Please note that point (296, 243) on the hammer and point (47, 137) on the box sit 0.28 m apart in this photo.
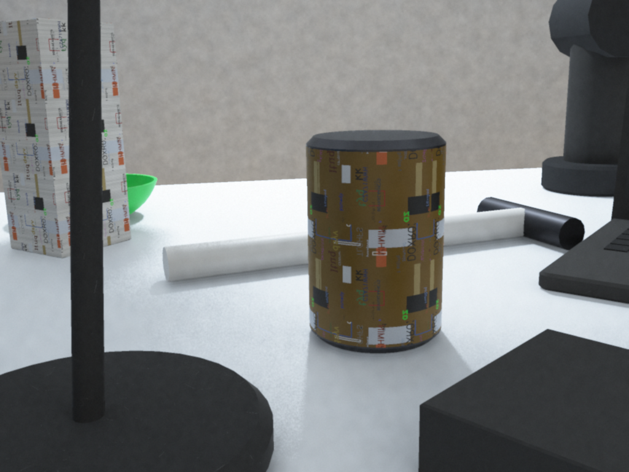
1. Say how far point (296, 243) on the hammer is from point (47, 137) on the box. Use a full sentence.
Taking depth into account, point (296, 243) on the hammer and point (47, 137) on the box are 0.28 m apart.
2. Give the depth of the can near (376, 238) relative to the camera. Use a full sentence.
In camera coordinates, the can near (376, 238) has a depth of 0.438 m.
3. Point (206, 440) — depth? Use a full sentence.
Point (206, 440) is at a depth of 0.31 m.
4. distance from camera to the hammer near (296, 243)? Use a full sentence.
The distance from the camera to the hammer near (296, 243) is 0.661 m.
